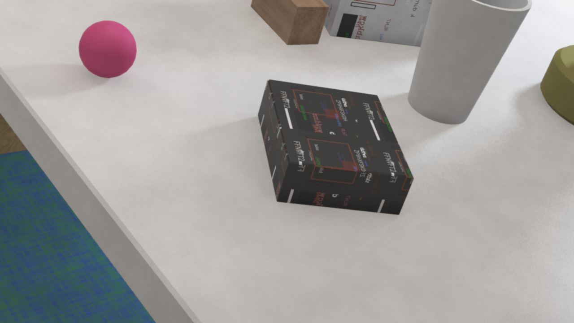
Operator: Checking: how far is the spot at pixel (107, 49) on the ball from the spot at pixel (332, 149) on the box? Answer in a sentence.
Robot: Measured in 3D, the distance from the spot at pixel (107, 49) on the ball to the spot at pixel (332, 149) on the box is 0.155 m.
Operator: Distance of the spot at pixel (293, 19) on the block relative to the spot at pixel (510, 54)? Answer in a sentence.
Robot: In the real scene, the spot at pixel (293, 19) on the block and the spot at pixel (510, 54) are separated by 0.221 m, point to point.
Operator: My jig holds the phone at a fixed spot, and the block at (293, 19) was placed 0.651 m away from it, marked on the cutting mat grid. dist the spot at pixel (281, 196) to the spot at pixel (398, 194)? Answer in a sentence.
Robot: The vector from the spot at pixel (281, 196) to the spot at pixel (398, 194) has a length of 0.069 m.
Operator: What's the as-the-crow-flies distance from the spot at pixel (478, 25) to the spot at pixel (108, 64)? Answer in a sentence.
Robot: In the real scene, the spot at pixel (478, 25) and the spot at pixel (108, 64) are separated by 0.242 m, point to point.
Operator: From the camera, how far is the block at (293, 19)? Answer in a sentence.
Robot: The camera sees the block at (293, 19) at a depth of 0.651 m.
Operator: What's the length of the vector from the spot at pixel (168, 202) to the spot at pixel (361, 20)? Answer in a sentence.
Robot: The segment joining the spot at pixel (168, 202) and the spot at pixel (361, 20) has a length of 0.291 m.
